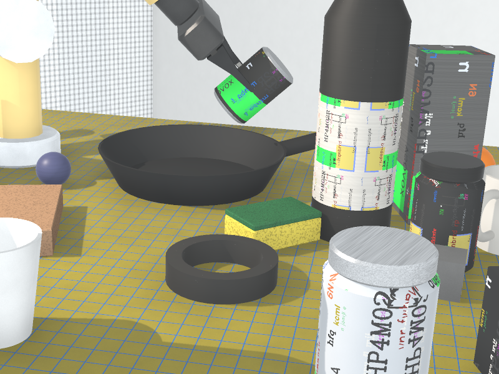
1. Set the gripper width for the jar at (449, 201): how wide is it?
Probably around 64 mm.
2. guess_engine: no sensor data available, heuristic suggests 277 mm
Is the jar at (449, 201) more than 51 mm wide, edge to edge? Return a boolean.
True
